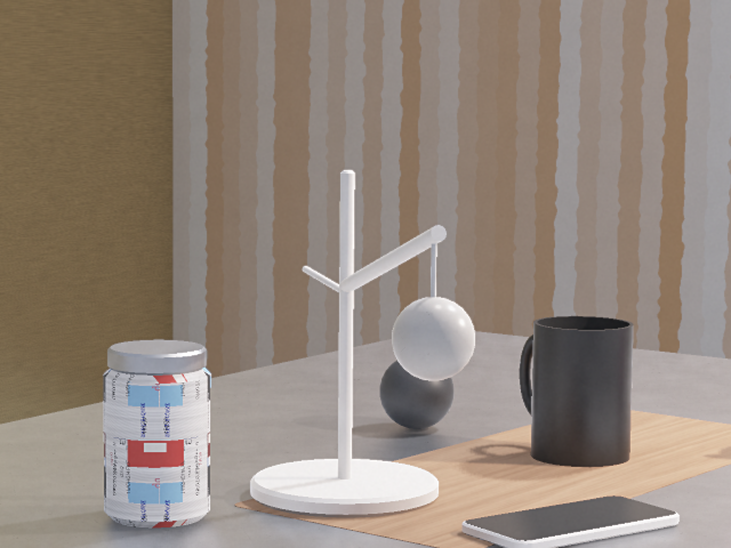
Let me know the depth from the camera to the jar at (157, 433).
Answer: ~1.44 meters
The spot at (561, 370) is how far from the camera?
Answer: ~1.66 meters
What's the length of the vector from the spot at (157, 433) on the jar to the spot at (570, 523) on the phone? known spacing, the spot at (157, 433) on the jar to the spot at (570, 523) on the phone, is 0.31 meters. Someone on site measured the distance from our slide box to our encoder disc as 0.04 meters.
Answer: 0.31 meters
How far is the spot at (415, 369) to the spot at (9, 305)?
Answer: ~4.25 meters
